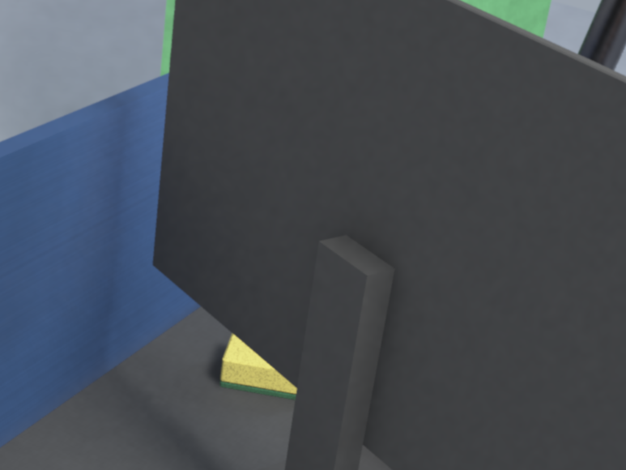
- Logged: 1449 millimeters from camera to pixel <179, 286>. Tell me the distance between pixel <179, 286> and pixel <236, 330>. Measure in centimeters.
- 11.3 centimeters
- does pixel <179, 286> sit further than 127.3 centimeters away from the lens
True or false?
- True
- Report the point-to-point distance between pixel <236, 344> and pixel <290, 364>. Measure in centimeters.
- 30 centimeters
